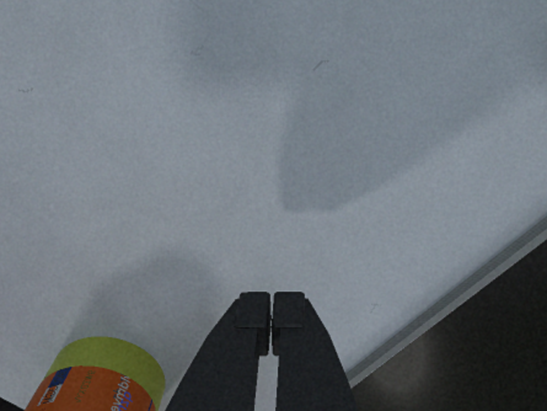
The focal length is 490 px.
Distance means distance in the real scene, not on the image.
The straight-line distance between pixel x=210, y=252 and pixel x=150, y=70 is 0.06 m.
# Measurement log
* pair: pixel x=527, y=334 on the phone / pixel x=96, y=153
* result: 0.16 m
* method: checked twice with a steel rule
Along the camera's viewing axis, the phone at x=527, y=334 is 0.17 m out.
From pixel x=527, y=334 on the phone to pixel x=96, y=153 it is 0.16 m.
